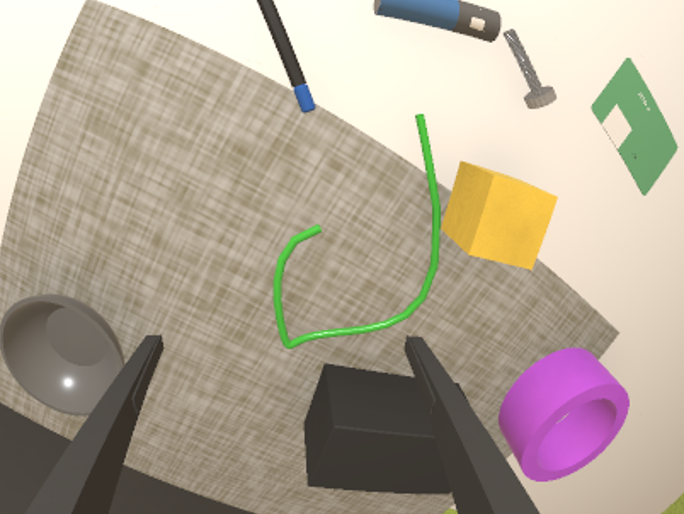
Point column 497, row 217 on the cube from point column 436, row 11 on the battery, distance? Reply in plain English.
Straight line: 107 mm.
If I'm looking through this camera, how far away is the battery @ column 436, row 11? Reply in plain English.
The camera is 183 mm from the battery @ column 436, row 11.
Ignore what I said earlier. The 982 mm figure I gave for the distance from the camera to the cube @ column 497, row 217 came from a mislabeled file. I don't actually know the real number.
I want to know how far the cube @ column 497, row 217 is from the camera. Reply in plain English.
201 mm from the camera.
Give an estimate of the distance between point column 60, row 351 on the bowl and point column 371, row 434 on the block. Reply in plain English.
Close to 214 mm.
